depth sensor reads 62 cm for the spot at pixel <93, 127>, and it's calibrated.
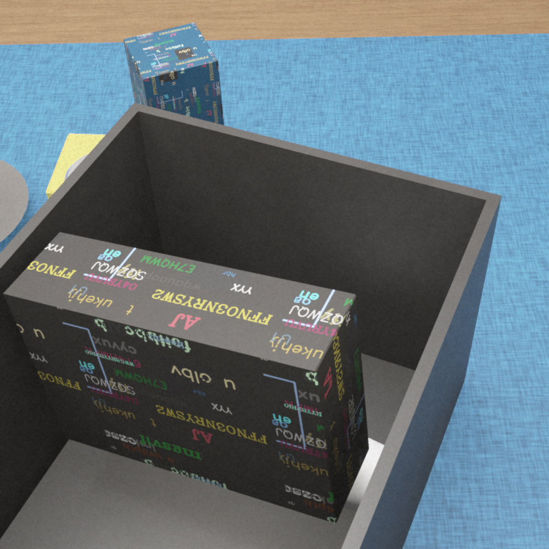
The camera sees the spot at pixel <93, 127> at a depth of 62 cm.
